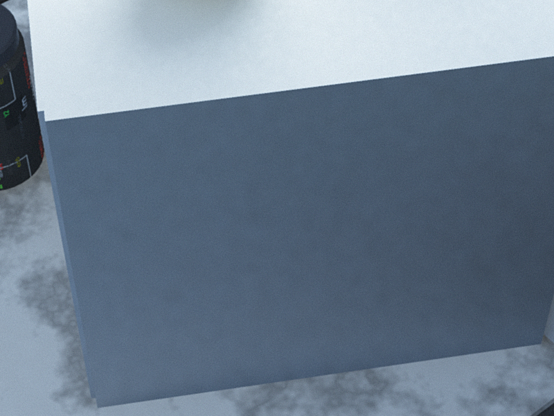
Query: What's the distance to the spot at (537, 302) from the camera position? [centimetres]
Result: 97.3 cm
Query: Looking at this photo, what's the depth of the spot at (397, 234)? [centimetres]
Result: 88.6 cm
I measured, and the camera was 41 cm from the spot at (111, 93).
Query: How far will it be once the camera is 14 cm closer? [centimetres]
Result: 27 cm
